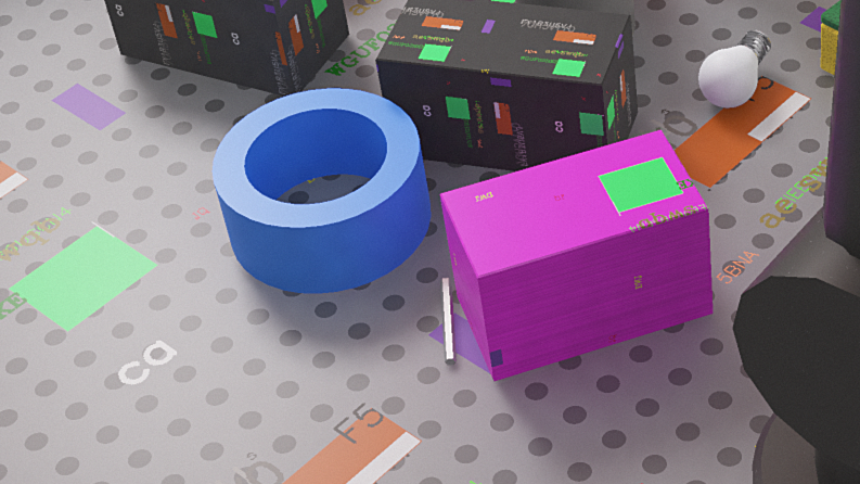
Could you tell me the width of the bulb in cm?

2.8

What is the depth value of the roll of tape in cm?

97.9

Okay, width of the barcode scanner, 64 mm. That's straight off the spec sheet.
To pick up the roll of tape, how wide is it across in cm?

10.6

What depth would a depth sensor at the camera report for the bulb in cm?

106.6

